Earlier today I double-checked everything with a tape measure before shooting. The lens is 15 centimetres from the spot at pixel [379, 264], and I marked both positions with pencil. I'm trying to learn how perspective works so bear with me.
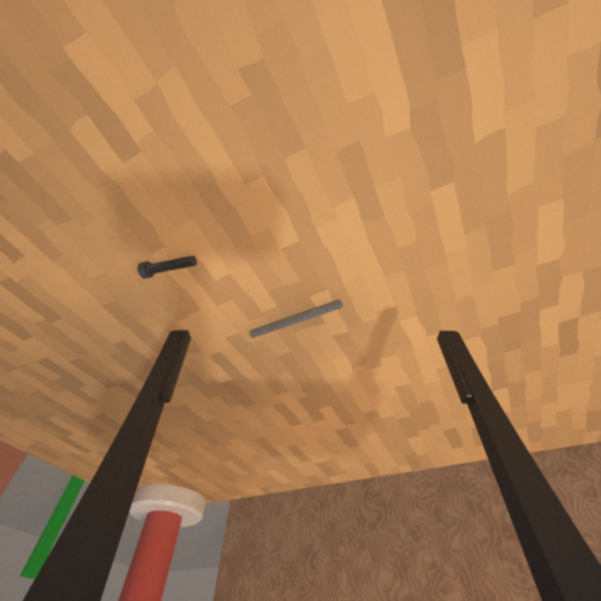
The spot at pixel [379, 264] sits 15 centimetres from the camera.
